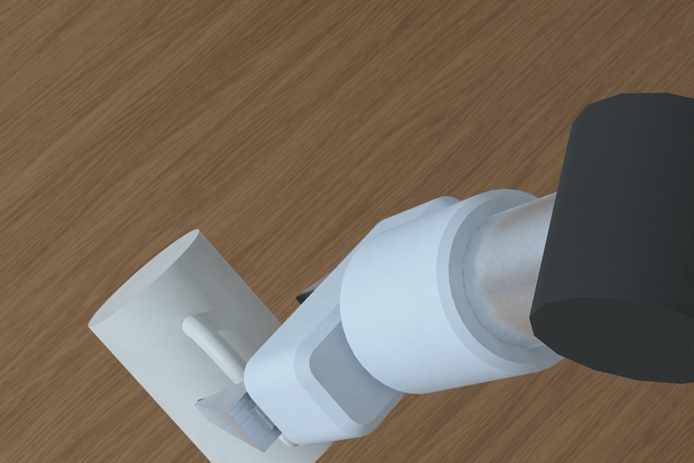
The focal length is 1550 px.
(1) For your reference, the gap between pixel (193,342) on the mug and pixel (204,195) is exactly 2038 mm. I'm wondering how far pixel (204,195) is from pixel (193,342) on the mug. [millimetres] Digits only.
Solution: 2038
